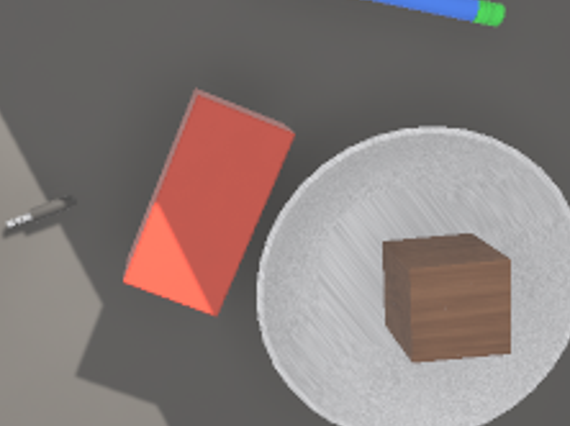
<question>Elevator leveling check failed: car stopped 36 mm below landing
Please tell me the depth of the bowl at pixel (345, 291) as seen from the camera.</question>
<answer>404 mm.</answer>
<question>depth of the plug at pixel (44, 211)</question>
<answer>367 mm.</answer>
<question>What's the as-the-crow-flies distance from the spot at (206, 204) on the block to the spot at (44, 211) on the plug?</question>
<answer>88 mm.</answer>
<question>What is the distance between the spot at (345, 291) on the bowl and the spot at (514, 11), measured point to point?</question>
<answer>164 mm.</answer>
